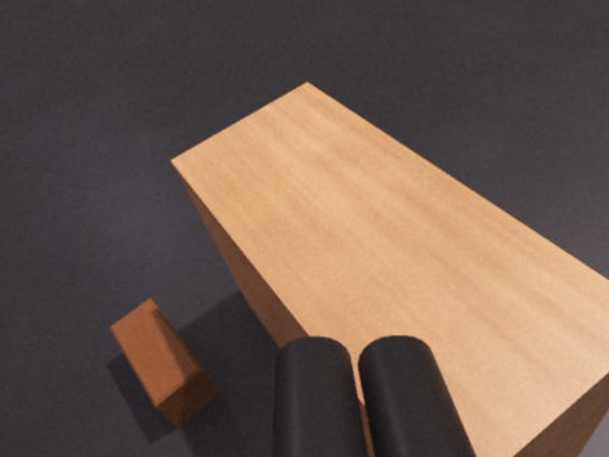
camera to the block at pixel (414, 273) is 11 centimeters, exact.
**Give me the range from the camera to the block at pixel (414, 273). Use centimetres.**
11 centimeters

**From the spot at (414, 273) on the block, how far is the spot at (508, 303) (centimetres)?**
2 centimeters

